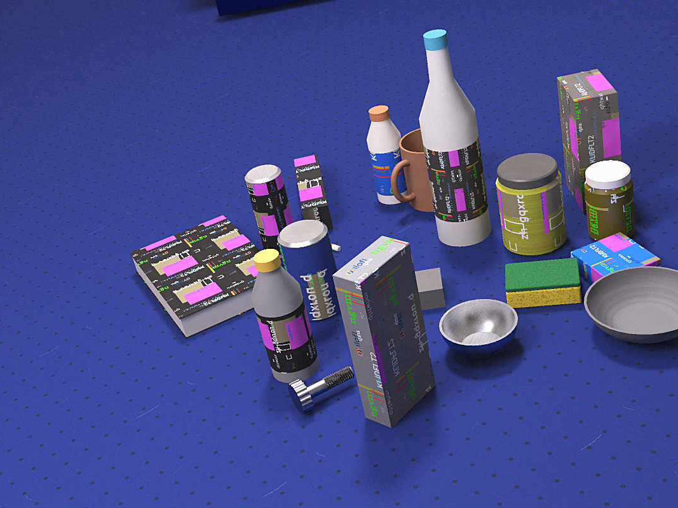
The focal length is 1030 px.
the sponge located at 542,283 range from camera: 127.8 centimetres
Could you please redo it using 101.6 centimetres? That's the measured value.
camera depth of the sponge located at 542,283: 101.6 centimetres
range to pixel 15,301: 124 centimetres
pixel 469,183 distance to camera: 111.3 centimetres
